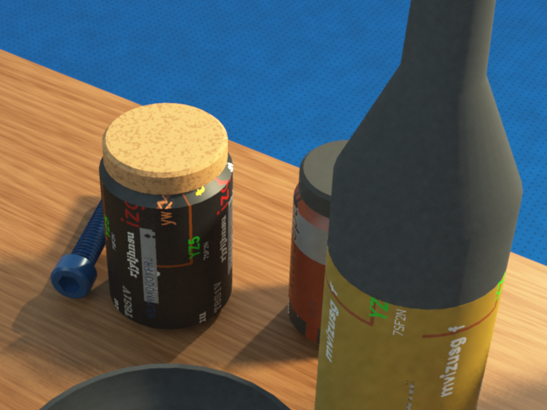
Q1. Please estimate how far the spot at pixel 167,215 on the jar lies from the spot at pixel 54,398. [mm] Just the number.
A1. 109

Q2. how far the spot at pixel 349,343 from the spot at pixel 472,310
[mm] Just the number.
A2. 55

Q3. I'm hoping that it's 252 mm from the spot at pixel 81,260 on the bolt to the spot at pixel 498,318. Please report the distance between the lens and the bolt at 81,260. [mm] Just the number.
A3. 648

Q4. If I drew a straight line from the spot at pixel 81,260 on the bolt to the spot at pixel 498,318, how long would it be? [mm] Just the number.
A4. 245

